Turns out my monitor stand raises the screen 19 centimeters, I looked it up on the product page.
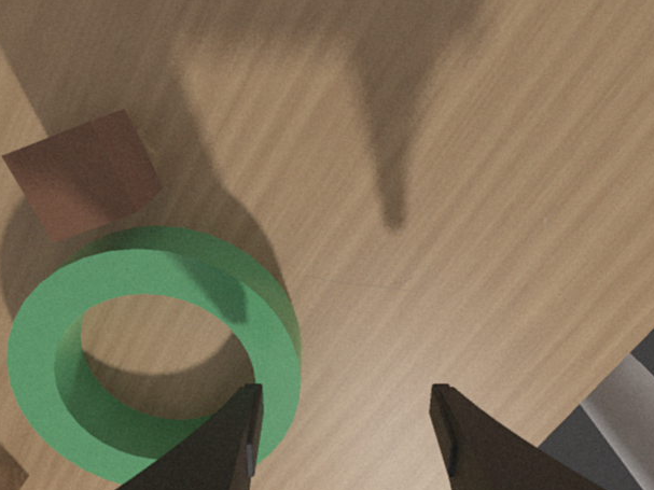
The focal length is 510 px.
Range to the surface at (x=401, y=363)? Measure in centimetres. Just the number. 22.2
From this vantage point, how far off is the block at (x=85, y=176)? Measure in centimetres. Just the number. 15.7
